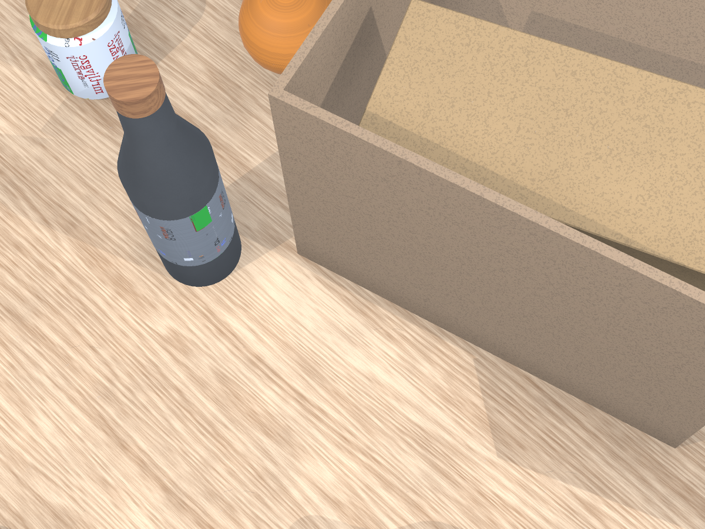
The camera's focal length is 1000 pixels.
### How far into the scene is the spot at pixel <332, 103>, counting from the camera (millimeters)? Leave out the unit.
630

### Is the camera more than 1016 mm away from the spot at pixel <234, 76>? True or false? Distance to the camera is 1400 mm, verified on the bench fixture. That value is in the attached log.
True.

